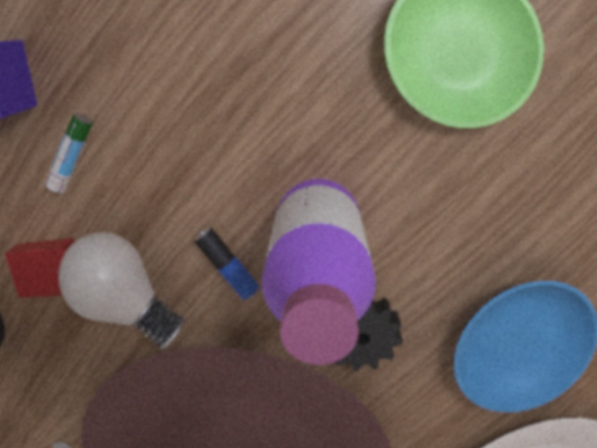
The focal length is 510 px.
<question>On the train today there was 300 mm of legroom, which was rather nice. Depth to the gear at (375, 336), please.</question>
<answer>322 mm</answer>
